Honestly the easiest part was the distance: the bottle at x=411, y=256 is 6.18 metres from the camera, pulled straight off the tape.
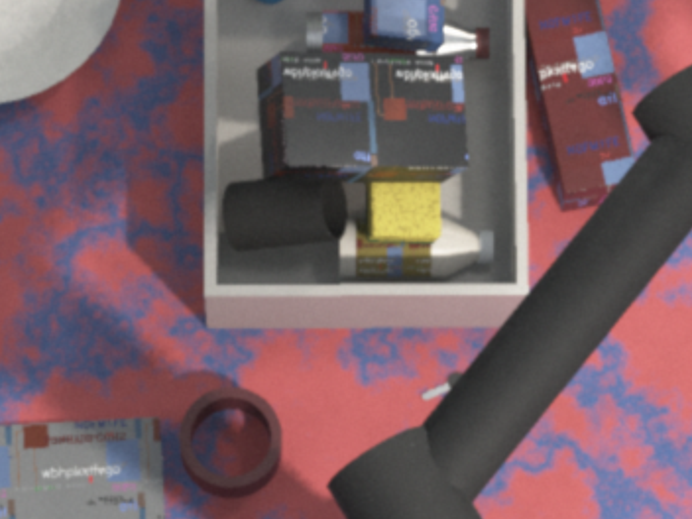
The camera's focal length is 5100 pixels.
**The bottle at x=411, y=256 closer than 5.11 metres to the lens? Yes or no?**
no

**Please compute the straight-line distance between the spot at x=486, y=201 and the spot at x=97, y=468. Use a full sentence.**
The distance from the spot at x=486, y=201 to the spot at x=97, y=468 is 0.58 metres.

